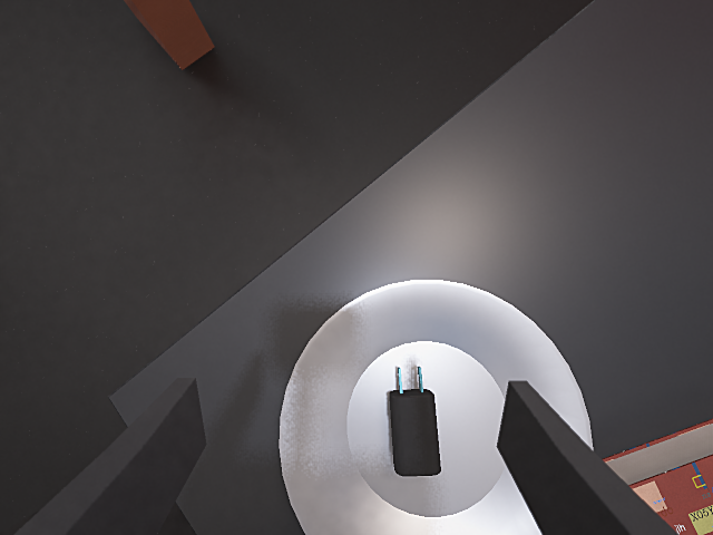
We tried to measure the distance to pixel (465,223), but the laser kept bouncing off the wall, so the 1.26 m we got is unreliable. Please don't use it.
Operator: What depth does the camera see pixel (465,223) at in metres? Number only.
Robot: 0.228
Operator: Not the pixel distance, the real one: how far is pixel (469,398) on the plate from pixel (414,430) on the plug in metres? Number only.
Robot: 0.046
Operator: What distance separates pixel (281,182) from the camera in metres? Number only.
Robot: 1.124
